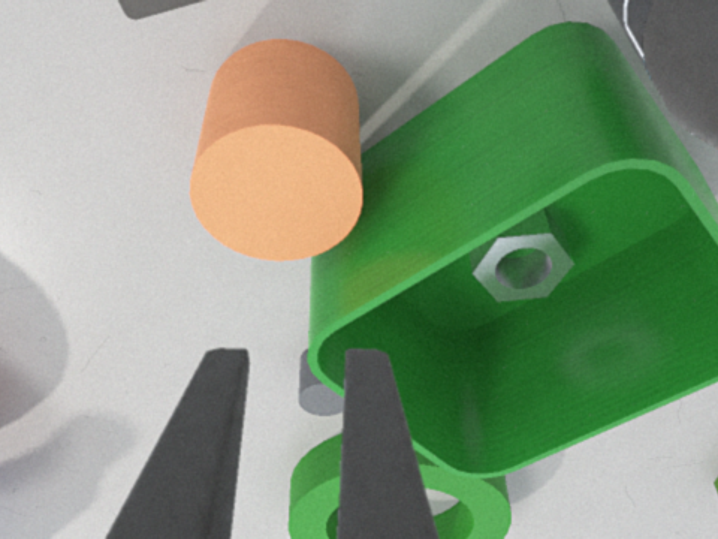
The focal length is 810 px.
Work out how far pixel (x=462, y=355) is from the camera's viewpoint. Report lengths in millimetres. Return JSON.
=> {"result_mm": 332}
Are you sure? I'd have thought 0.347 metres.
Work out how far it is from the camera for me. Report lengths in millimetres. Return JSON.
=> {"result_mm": 332}
